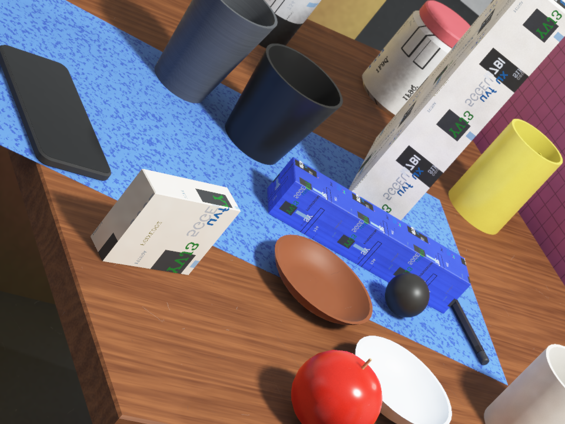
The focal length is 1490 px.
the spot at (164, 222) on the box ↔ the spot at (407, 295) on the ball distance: 11.5in
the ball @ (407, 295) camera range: 51.4in
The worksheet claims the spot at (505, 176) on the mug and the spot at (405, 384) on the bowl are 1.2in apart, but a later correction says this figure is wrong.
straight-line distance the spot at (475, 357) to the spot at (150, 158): 14in
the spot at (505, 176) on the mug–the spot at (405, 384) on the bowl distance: 15.8in
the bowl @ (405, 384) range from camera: 48.6in
